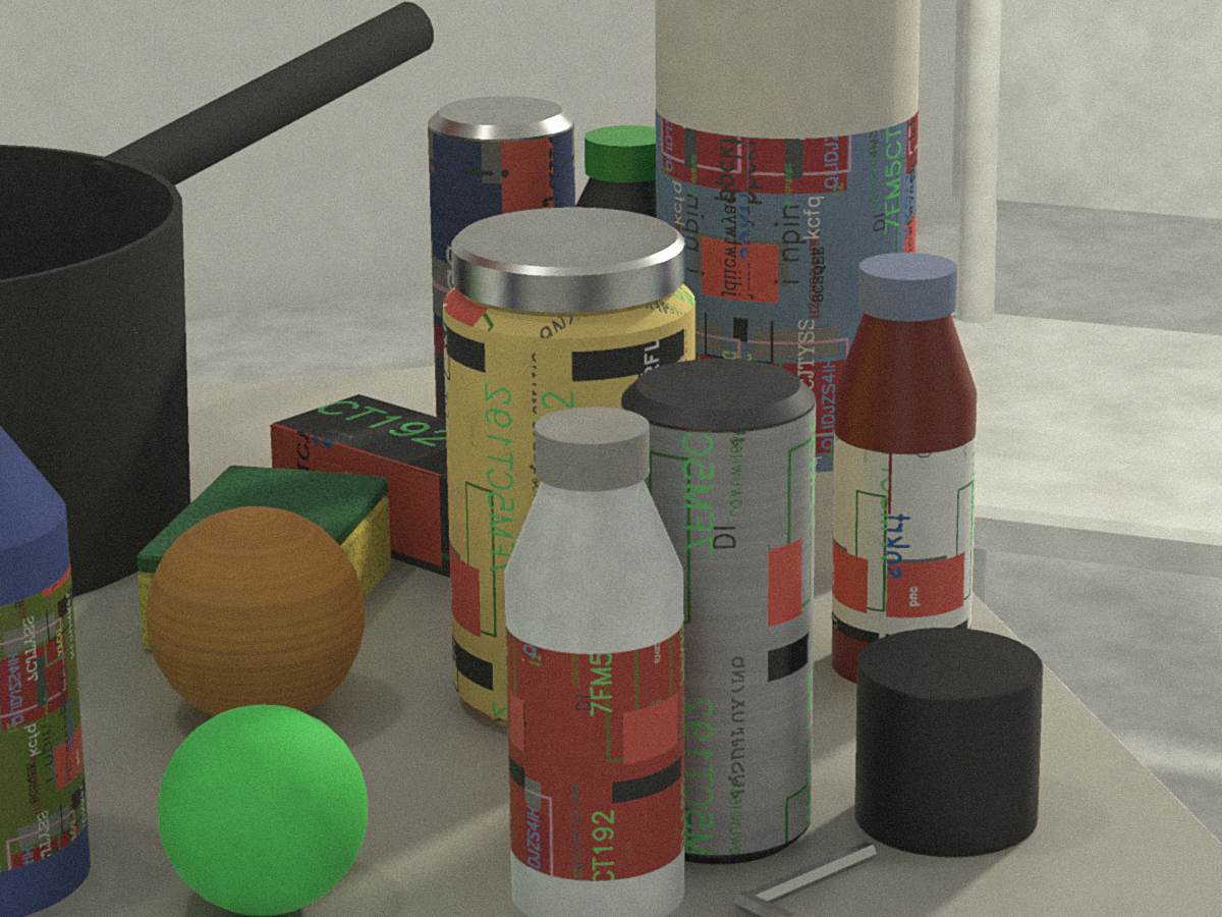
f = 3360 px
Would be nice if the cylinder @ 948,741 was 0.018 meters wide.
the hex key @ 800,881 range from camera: 0.922 meters
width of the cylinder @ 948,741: 0.052 meters
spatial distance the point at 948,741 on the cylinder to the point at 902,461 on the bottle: 0.124 meters
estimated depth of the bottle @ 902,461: 1.027 meters
